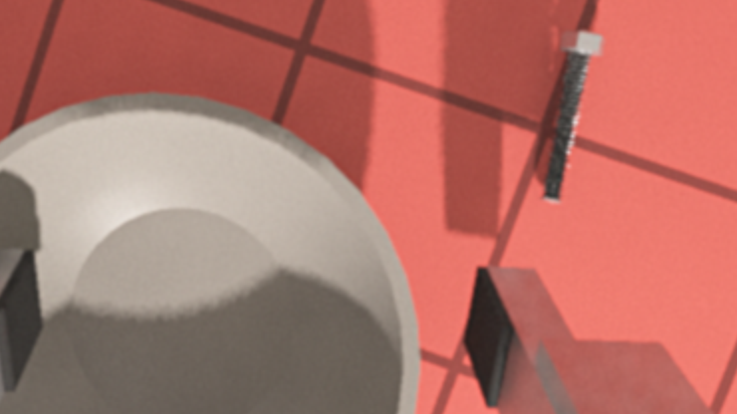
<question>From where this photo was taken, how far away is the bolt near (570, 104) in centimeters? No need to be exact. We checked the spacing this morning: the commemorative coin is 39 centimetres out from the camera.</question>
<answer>17 centimetres.</answer>
